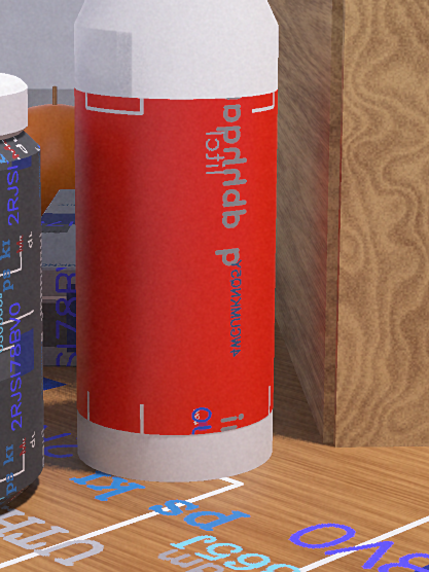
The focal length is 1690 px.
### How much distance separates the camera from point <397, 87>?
0.529 m.

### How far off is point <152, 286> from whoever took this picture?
0.508 m.

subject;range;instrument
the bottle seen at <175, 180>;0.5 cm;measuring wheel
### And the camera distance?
About 0.5 m, going by the photo. Is 0.5 cm a typo?

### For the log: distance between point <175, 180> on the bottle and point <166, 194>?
0.005 m.

